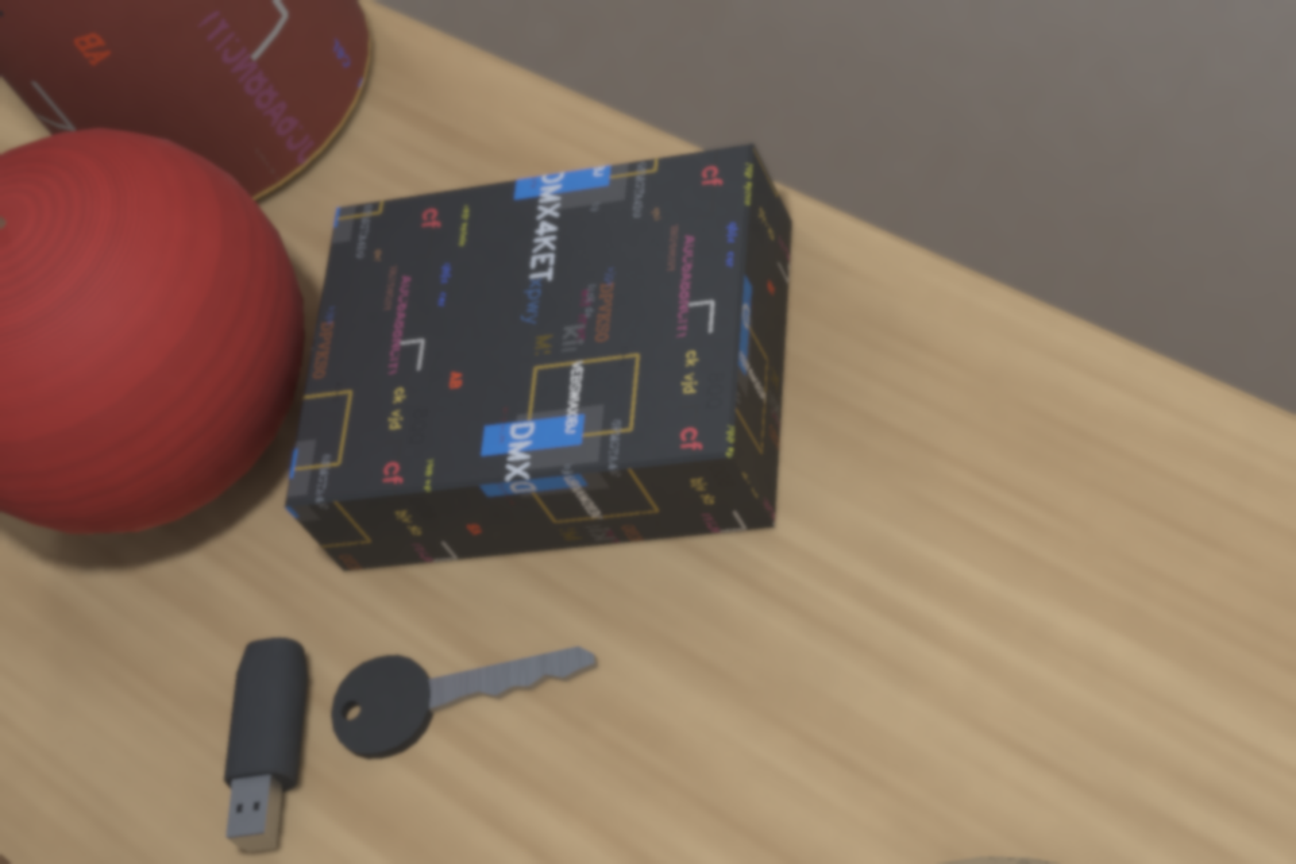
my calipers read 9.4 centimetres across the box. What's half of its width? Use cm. 4.7 cm
